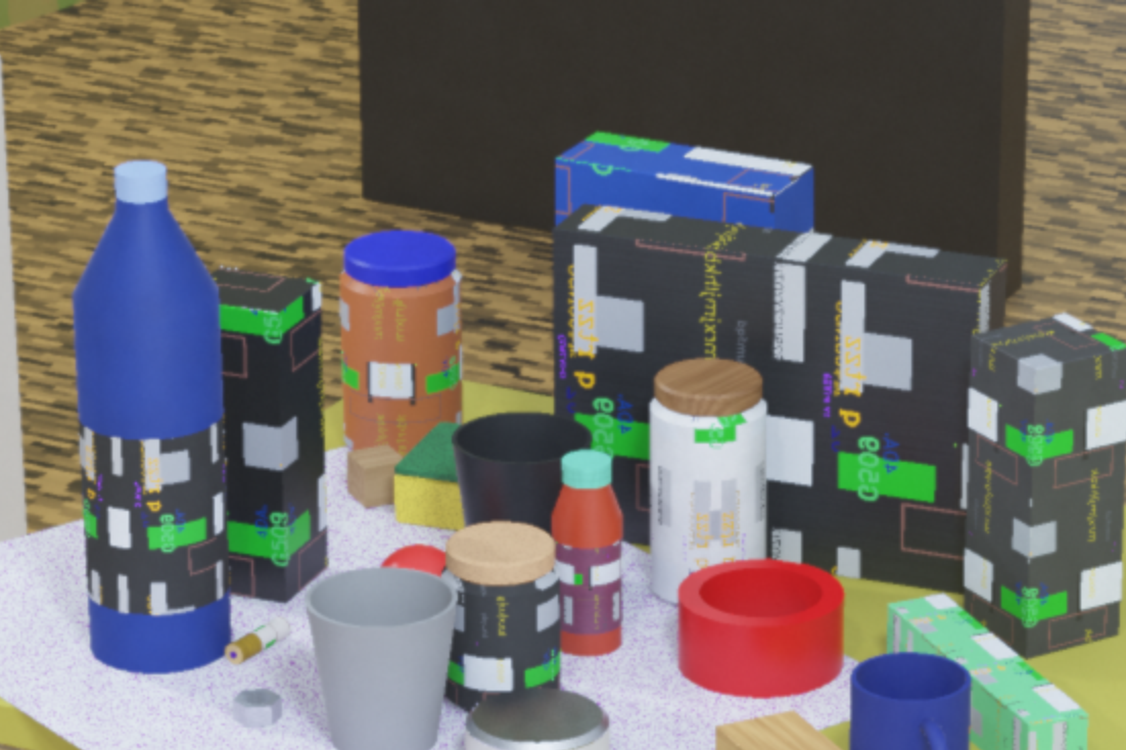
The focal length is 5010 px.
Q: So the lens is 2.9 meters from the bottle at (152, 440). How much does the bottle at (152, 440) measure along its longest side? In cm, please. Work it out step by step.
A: Distance ≈ 290.0 cm (given)
Endpoints: (139, 162), (164, 674)
Span in pixels = √((164 - 139)² + (674 - 162)²) = 513 px
Real span = distance · span in pixels / focal length = 290.0 · 513 / 5010 = 29.7 cm
